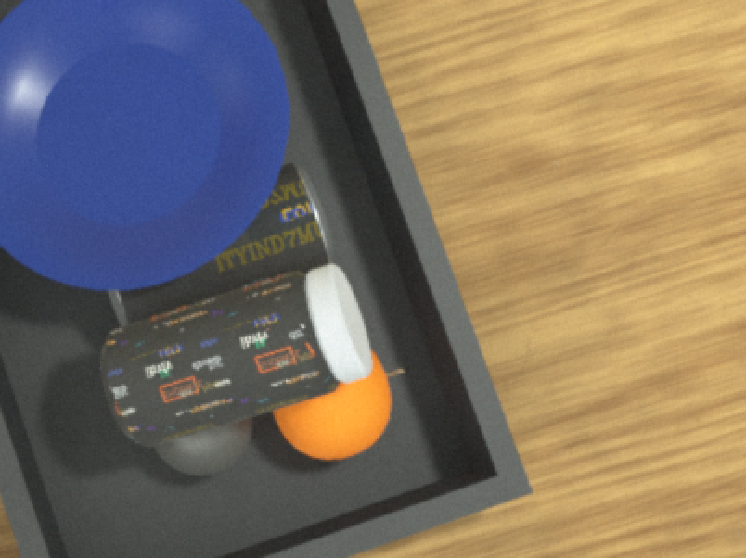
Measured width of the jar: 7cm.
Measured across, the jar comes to 7cm.
